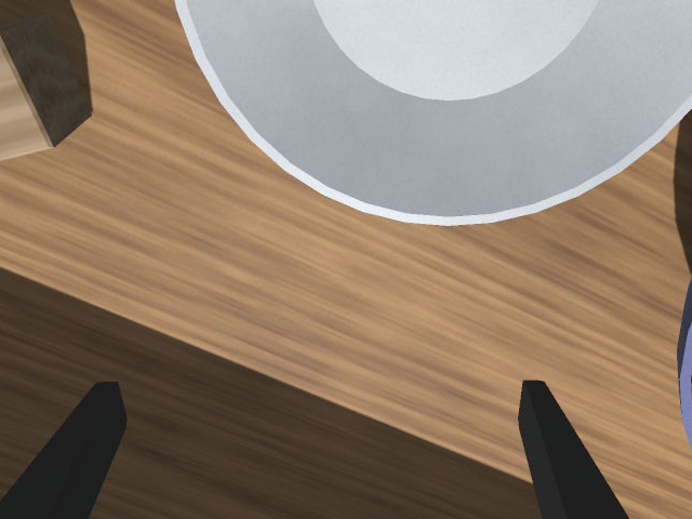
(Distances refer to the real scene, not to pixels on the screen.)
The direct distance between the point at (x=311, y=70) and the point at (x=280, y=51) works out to 1.1 cm.
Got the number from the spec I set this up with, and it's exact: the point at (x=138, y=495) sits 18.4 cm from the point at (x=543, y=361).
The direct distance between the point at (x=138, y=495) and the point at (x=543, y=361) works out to 18.4 cm.
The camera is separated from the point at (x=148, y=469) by 29.5 cm.
